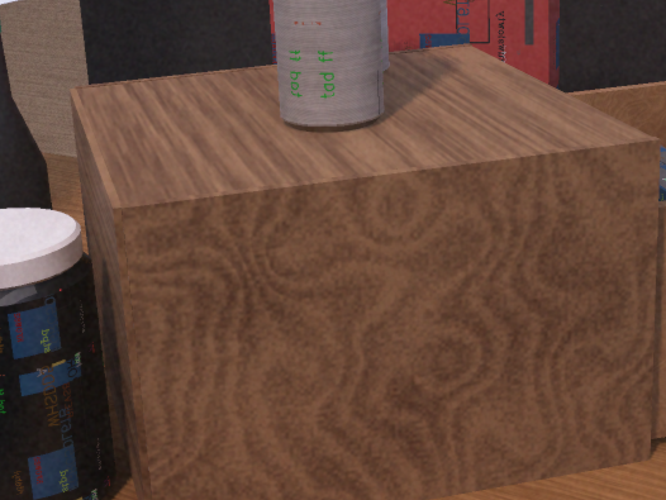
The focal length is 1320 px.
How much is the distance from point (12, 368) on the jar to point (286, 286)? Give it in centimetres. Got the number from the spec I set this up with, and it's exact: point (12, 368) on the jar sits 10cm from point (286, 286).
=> 10cm.
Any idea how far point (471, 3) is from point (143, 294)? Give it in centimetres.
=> 30cm.
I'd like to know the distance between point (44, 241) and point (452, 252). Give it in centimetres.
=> 14cm.
